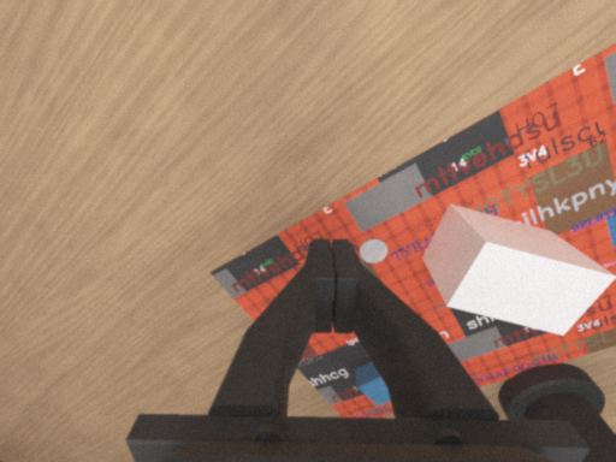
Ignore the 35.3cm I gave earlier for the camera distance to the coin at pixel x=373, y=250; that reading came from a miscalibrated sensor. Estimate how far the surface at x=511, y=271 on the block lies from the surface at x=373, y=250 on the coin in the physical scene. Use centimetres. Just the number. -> 9.8
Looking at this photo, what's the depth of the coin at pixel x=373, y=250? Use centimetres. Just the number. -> 25.3
